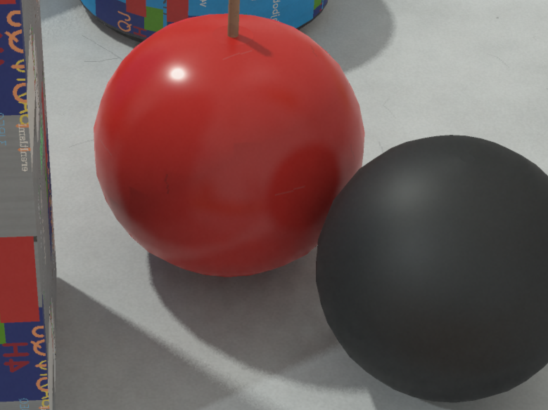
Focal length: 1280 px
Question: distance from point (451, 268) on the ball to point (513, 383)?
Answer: 33mm

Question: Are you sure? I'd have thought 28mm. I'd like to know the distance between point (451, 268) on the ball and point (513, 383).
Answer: 33mm

